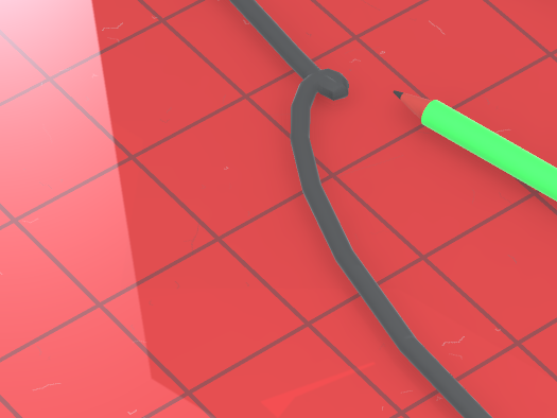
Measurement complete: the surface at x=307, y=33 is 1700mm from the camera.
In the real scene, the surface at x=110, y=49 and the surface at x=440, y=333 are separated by 226mm, point to point.
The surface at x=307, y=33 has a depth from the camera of 1700mm.
